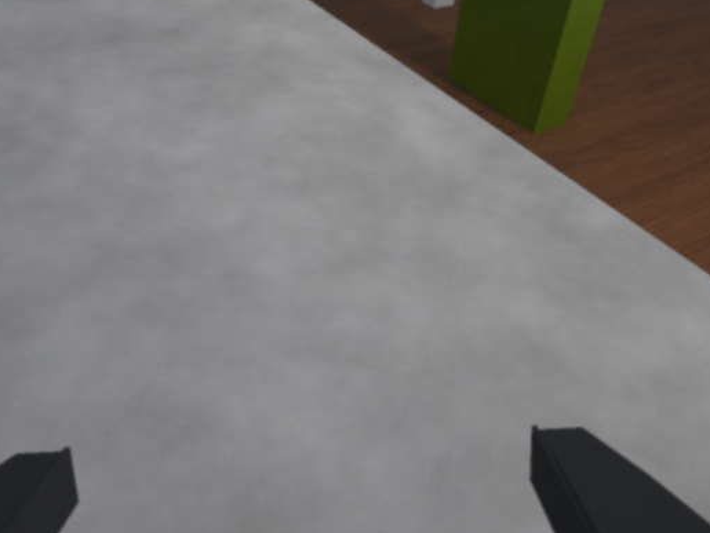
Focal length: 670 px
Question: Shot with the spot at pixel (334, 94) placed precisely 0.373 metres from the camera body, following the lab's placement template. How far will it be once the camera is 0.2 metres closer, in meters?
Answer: 0.173 metres

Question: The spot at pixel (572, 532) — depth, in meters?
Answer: 0.081 metres

